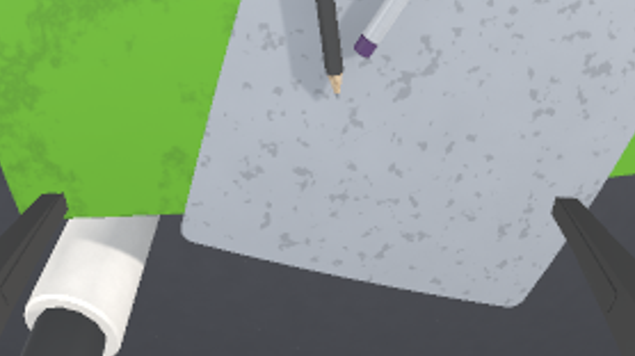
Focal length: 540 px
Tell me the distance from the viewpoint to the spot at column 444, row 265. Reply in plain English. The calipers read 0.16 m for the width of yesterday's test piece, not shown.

That's 0.413 m.

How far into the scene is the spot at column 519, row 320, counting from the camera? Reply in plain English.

1.514 m or so.

